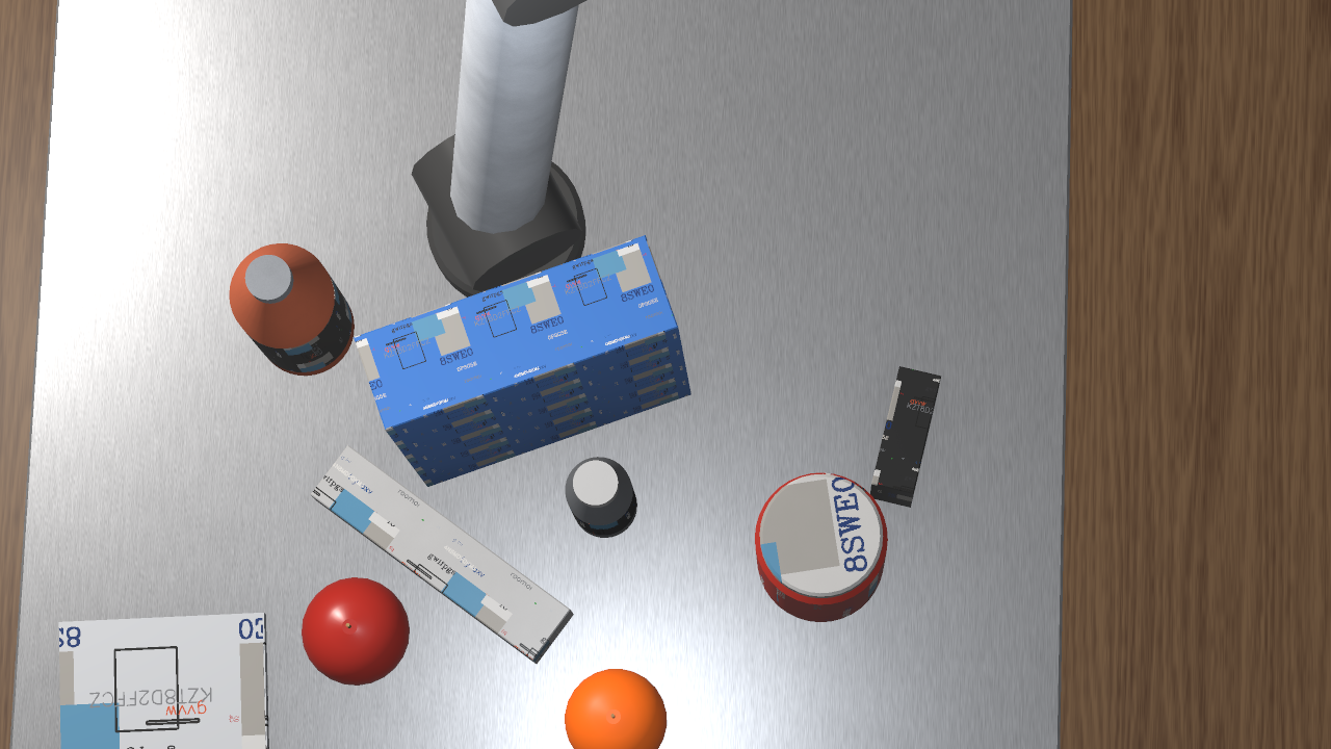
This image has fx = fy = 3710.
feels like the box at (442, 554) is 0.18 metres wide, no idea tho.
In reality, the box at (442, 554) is 0.04 metres wide.
